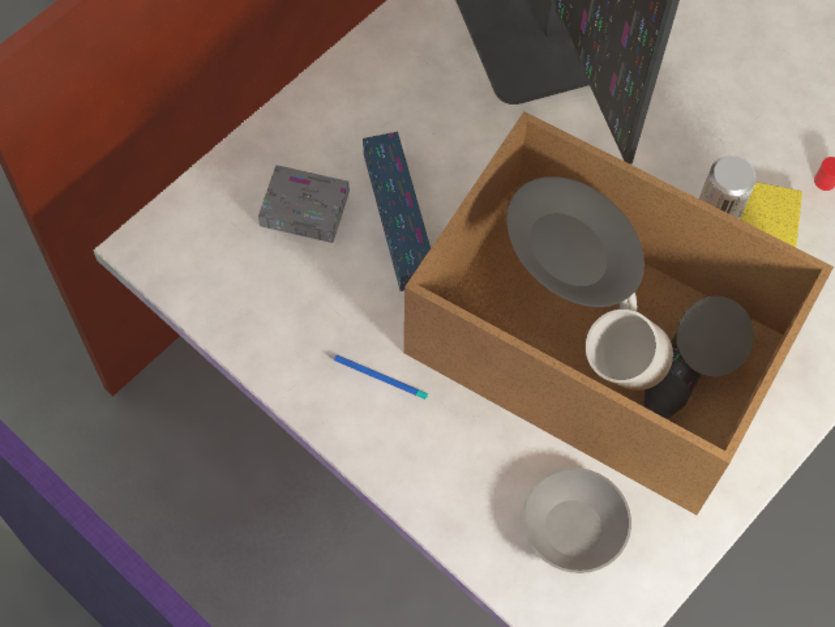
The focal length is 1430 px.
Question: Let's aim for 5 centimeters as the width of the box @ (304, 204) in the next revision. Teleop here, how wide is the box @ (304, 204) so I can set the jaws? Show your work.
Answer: Distance from the camera: about 171.5 cm
Endpoints: (265, 194), (342, 212)
Size in pixels = sqrt((342 - 265)^2 + (212 - 194)^2) = 79 px
Physical size = distance from the camera * size in pixels / focal length = 171.5 * 79 / 1430 = 9.5 cm
